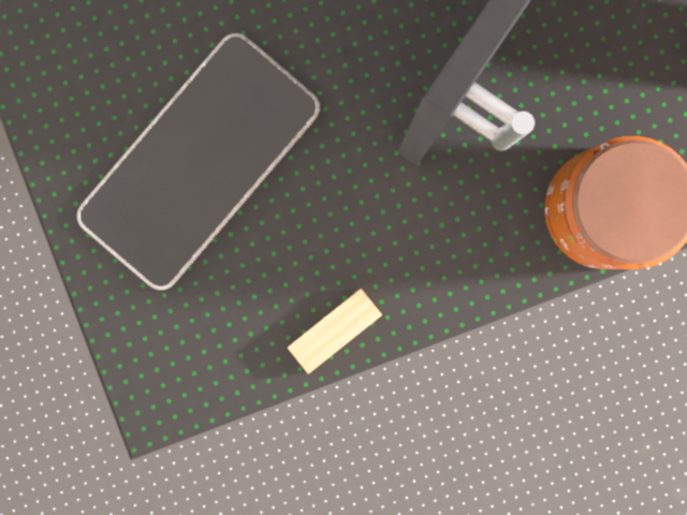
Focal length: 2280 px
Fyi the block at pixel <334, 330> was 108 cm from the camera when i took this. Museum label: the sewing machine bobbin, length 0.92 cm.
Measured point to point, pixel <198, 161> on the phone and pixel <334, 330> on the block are 10 cm apart.
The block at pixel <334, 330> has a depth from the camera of 108 cm.
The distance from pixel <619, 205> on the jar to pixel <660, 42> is 15 cm.
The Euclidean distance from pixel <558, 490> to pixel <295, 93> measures 79 cm.
